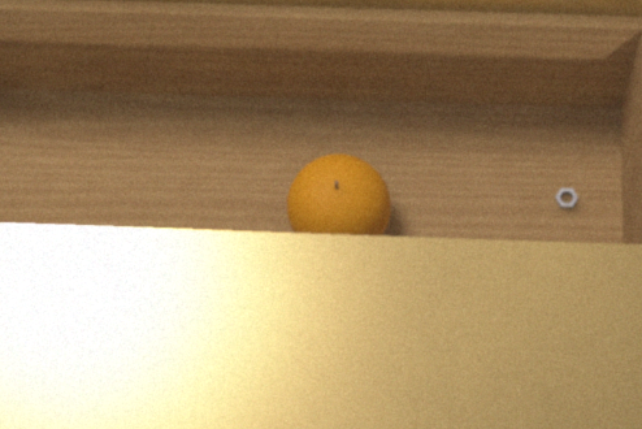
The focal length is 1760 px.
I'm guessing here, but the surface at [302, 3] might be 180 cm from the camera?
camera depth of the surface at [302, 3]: 109.6 cm
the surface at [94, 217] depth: 118.5 cm
